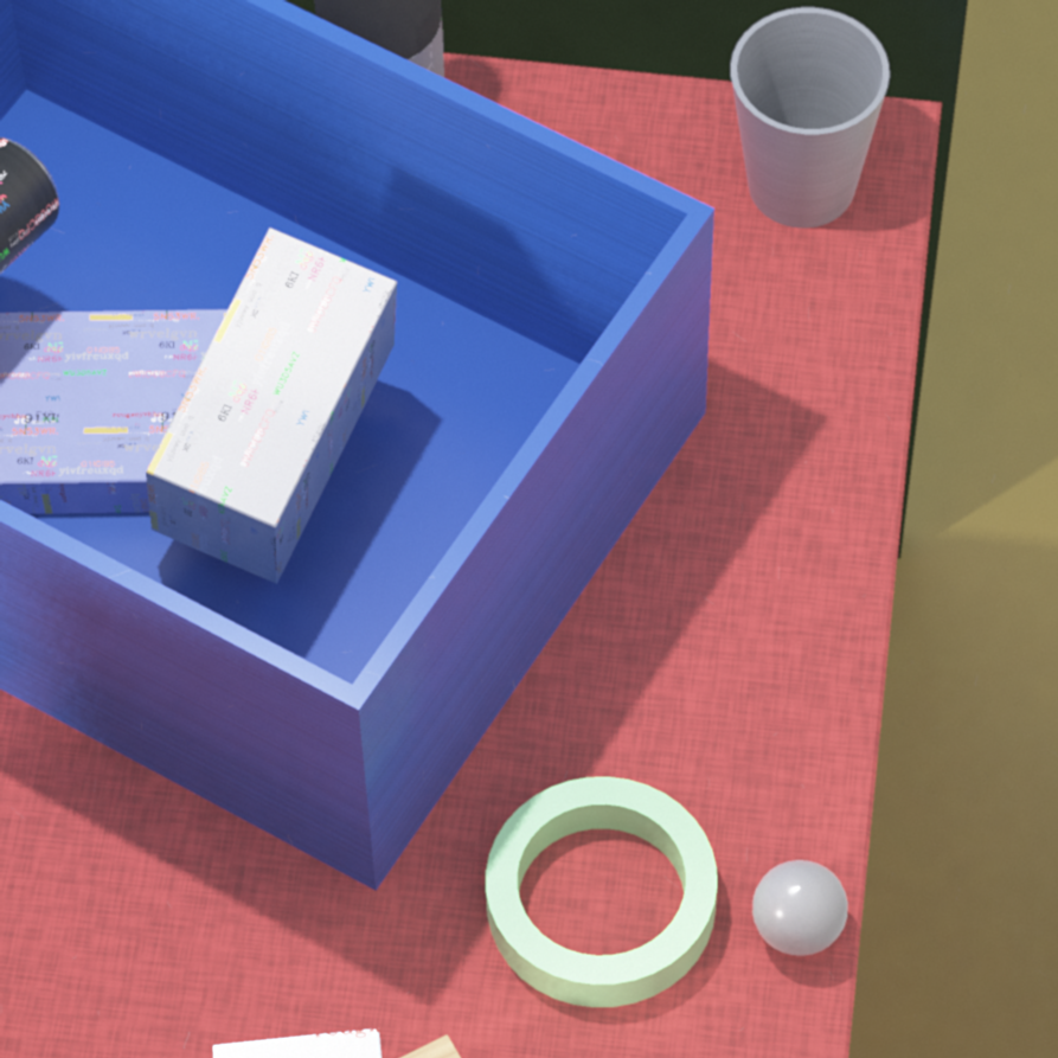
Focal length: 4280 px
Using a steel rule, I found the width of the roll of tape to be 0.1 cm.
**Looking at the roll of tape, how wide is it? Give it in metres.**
About 0.1 metres, going by the photo. Is 0.1 cm a typo?

